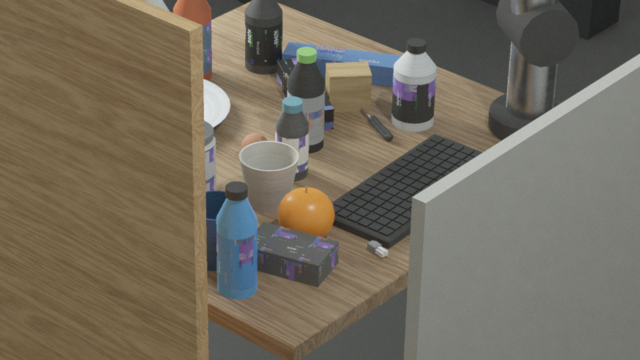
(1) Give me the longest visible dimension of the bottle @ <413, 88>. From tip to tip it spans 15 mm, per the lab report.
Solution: It looks closer to 15 cm, so I'd double-check that 15 mm.
